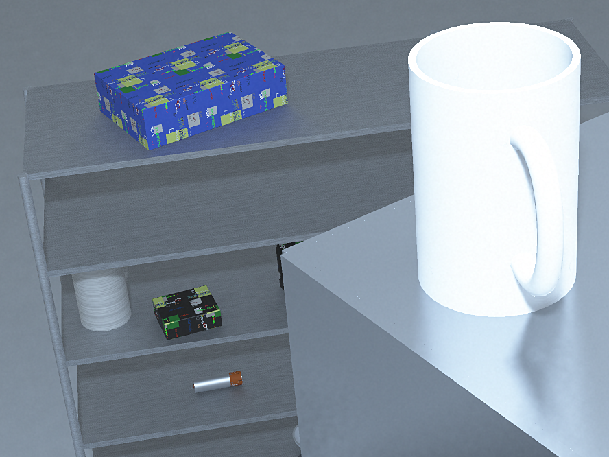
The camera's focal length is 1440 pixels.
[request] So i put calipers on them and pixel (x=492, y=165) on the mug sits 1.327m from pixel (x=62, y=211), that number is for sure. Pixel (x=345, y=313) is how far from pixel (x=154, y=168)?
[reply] 1.326m
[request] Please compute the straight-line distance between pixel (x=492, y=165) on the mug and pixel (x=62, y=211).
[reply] 1.327m
